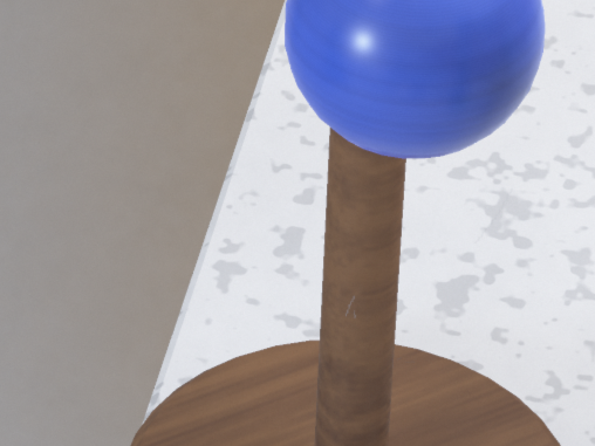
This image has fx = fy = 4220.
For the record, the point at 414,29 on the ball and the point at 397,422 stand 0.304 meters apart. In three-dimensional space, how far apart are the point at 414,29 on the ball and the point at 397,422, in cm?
30.4 cm.
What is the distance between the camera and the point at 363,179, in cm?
Roughly 88.1 cm.
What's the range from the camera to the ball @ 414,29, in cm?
Roughly 67 cm.
